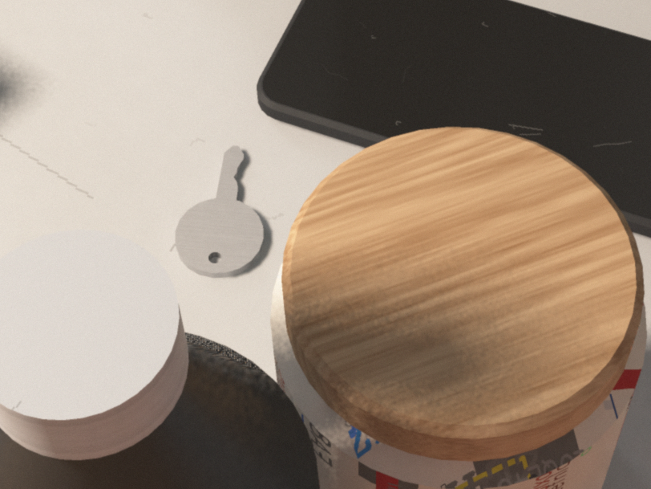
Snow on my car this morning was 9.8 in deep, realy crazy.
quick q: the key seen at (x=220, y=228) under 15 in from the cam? Nope
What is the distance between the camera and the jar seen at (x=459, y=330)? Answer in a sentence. It's roughly 12.1 in from the lens.
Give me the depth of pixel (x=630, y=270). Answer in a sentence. It's roughly 12.4 in from the lens.
